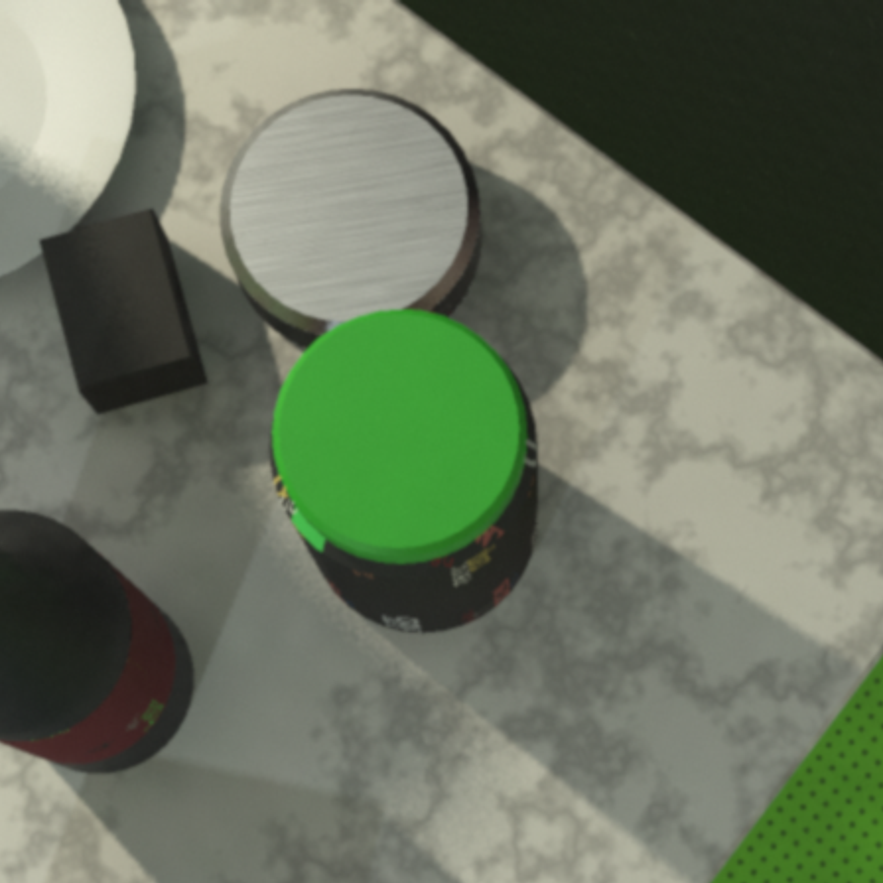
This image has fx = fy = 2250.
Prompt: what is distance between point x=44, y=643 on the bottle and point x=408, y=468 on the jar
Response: 0.108 m

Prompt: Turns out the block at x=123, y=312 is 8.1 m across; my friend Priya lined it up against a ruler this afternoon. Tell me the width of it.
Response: Roughly 0.04 m. The 8.1 m figure must have the wrong number or unit.

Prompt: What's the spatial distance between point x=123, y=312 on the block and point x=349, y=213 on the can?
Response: 0.079 m

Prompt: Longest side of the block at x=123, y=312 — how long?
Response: 0.059 m

